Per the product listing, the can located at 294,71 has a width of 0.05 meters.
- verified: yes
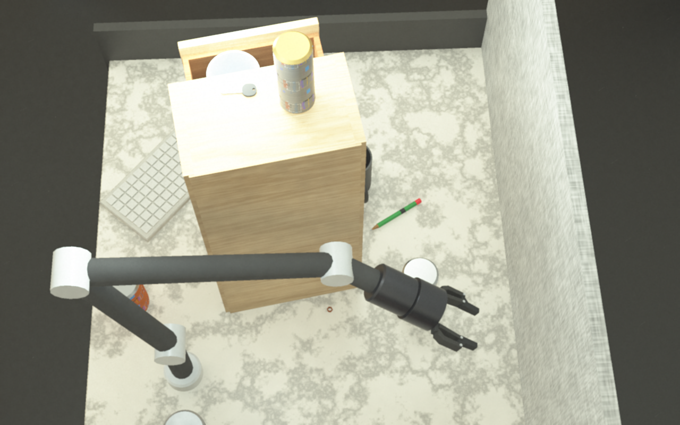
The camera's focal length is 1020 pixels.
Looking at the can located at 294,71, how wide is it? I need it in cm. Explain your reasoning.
Actual size = 5.0 cm (your figure)
So the width is 5.0 cm.
